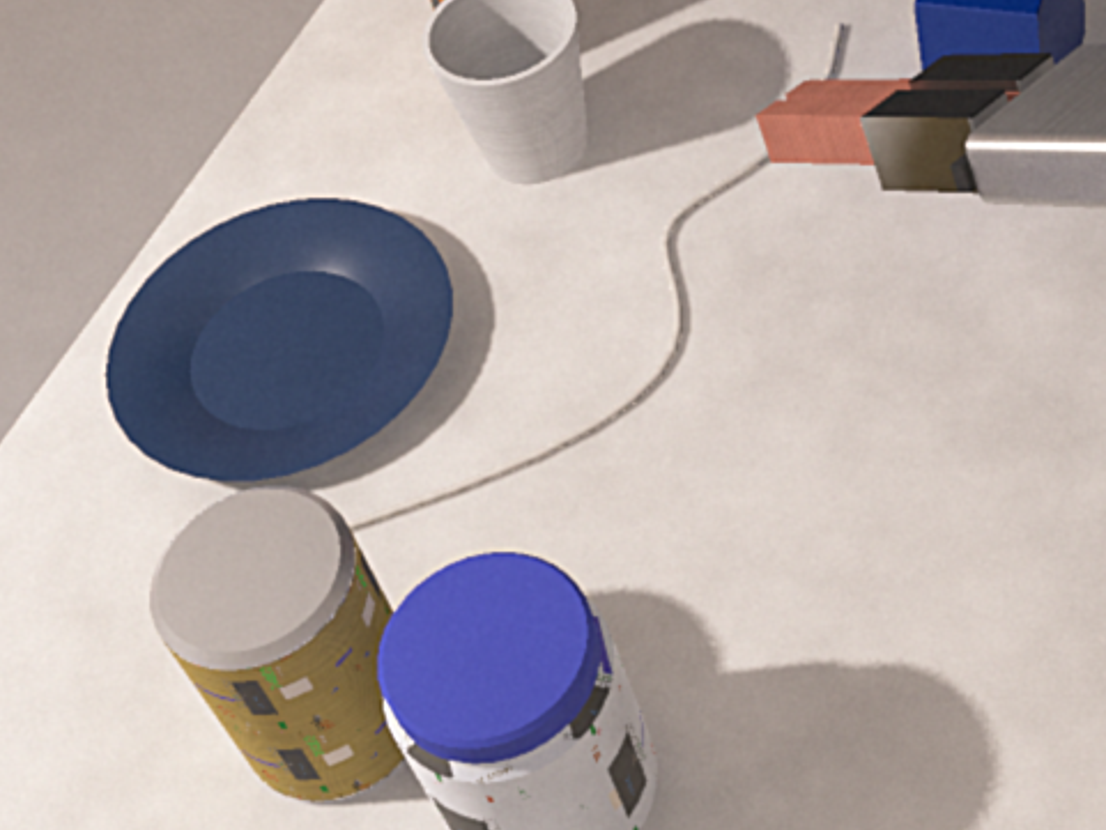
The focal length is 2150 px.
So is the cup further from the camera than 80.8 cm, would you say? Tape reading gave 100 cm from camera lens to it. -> yes
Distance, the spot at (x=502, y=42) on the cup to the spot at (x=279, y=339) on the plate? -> It comes to 17.1 cm.
